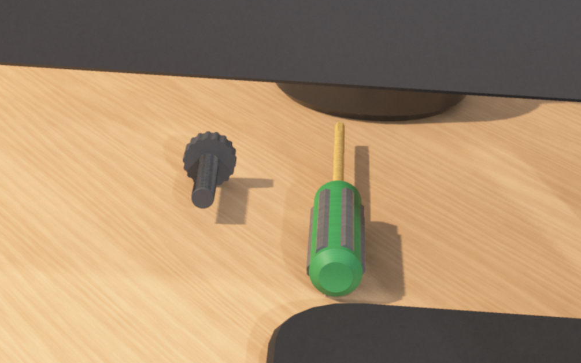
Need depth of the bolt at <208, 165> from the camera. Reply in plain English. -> About 46.9 cm.
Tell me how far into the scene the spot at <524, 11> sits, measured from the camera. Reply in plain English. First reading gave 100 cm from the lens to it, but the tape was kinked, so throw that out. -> The camera is 26.4 cm from the spot at <524, 11>.
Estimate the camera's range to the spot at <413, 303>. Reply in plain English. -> 41.2 cm.
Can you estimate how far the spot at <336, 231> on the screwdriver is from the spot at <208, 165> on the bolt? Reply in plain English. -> Approximately 7.1 cm.
